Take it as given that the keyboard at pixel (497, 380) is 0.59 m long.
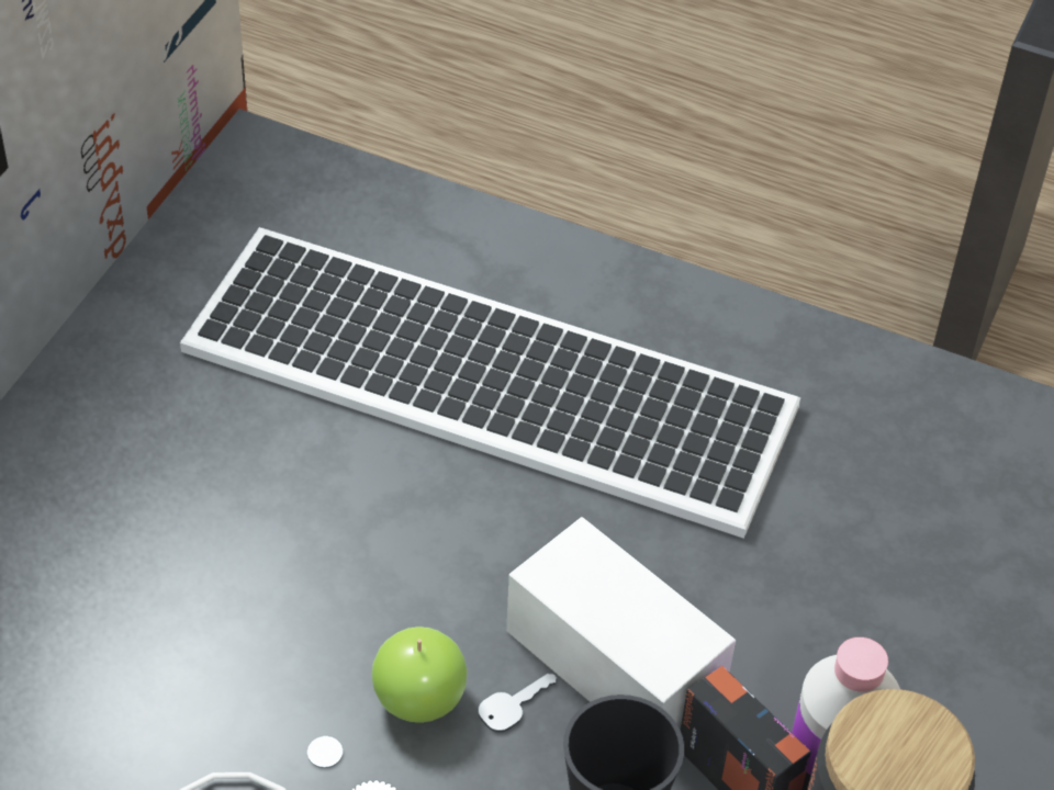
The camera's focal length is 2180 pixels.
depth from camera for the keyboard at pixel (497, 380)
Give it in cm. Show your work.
Actual size ≈ 59.0 cm (your figure)
Edges: (220, 285), (772, 468)
Apparent size = √((772 - 220)² + (468 - 285)²) = 582 px
Distance from the camera = focal length × actual size / apparent size = 2180 × 59.0 / 582 = 221.0 cm
